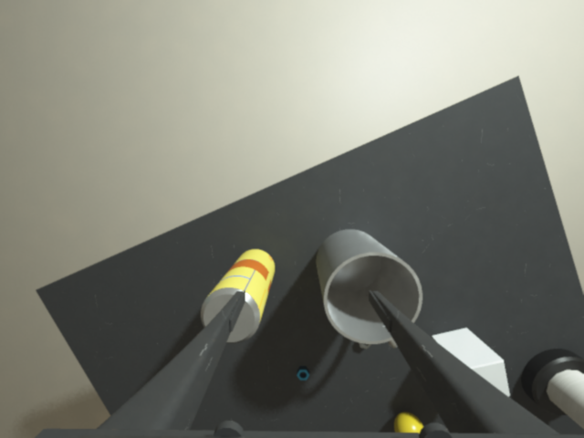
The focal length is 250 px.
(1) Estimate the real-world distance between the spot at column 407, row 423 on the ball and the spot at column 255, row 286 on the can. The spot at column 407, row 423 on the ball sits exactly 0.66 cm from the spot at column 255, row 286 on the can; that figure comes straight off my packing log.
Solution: It looks closer to 31.4 cm, so I'd double-check that 0.66 cm.
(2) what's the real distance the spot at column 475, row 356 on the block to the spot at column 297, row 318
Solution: 22.5 cm.
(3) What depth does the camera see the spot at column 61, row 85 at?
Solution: 102.8 cm.
